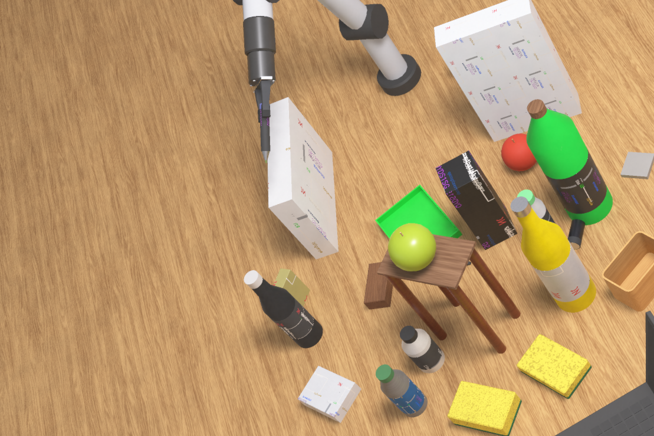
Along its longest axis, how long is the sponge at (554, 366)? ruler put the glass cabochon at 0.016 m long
0.11 m.

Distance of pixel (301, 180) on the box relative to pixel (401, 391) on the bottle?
0.52 m.

